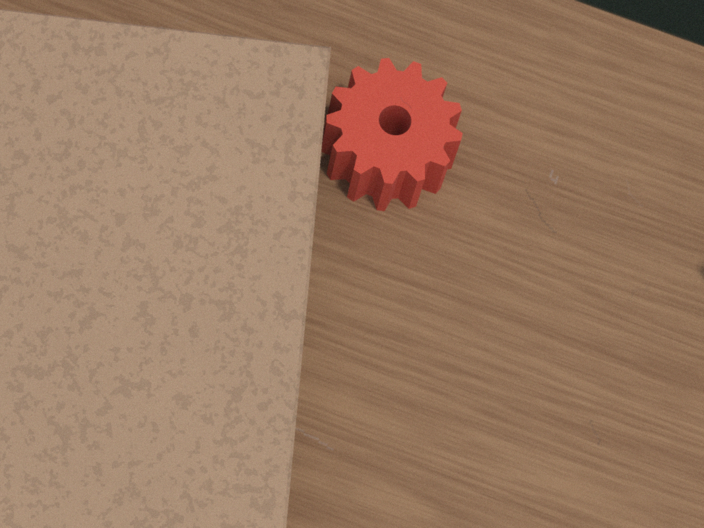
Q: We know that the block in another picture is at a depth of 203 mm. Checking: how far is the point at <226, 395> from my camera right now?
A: 584 mm
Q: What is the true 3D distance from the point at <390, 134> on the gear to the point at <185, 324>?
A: 85 mm
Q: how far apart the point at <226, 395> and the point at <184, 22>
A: 113 mm
